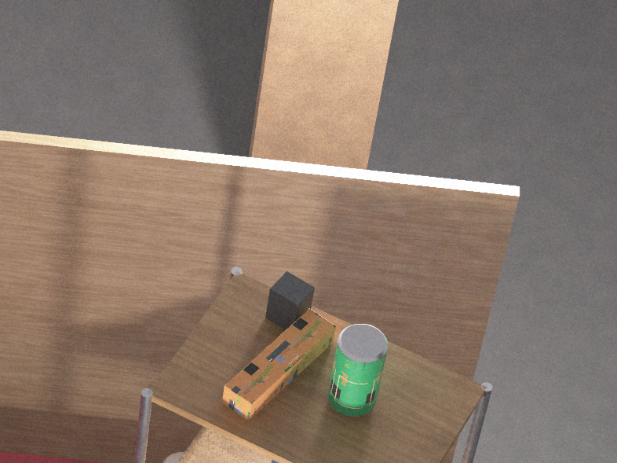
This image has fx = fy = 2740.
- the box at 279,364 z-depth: 12 feet
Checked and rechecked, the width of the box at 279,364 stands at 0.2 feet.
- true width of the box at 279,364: 0.2 feet
